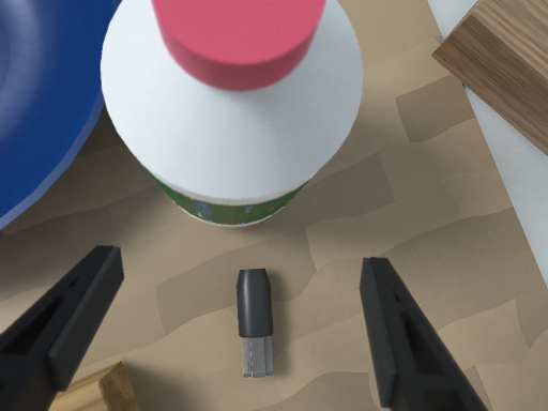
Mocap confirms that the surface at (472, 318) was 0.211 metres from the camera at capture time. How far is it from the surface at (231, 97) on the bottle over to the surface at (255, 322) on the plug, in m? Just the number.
0.114
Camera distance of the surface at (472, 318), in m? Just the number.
0.211
